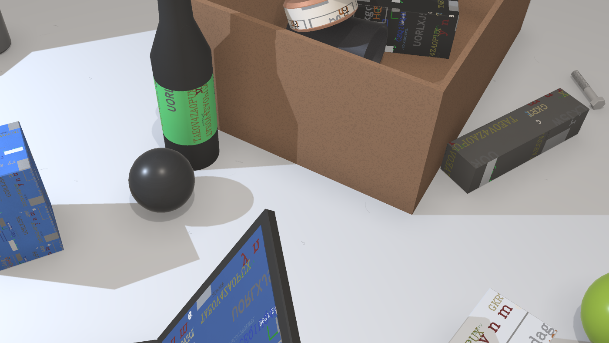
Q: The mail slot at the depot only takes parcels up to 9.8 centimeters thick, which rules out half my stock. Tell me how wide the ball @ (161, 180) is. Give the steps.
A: Depth ~ 64.4 cm
Endpoints: (128, 185), (194, 174)
Apparent span = sqrt((194 - 128)**2 + (185 - 174)**2) = 67 px
Focal length ~ 640 px
Physical span = depth * apparent span / focal length = 64.4 * 67 / 640 = 6.7 cm
